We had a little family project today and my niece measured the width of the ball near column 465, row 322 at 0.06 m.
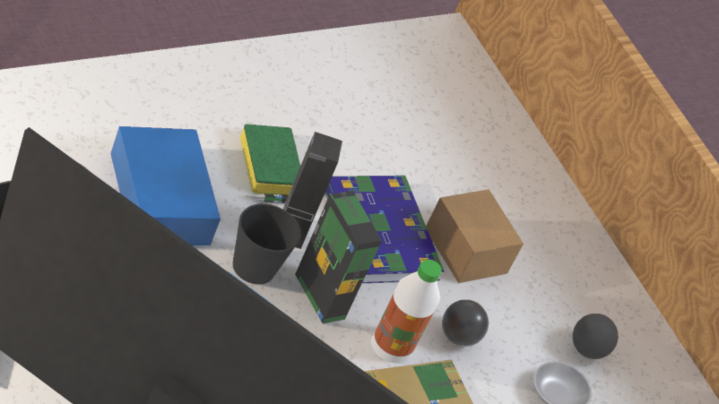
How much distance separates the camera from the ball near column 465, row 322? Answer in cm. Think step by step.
Physical size = 6.0 cm, as given
Edge pixels: (448, 339), (481, 306)
Size in the image = sqrt((481 - 448)^2 + (339 - 306)^2) = 47 px
Focal length: about 2170 px
Distance = focal length * physical size / size in the image = 2170 * 6.0 / 47 = 277.0 cm
